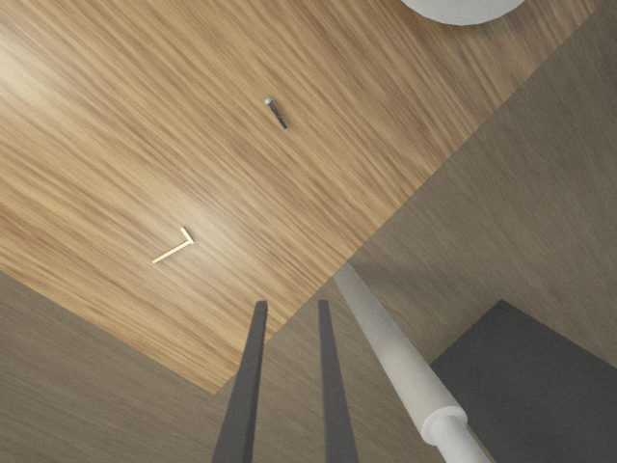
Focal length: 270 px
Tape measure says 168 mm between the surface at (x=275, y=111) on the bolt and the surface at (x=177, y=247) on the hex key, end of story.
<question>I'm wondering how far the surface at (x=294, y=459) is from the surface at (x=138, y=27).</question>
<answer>approx. 1458 mm</answer>
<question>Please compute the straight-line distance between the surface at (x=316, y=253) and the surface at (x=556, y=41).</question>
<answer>approx. 341 mm</answer>
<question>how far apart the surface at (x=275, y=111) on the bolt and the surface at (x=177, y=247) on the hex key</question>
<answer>168 mm</answer>
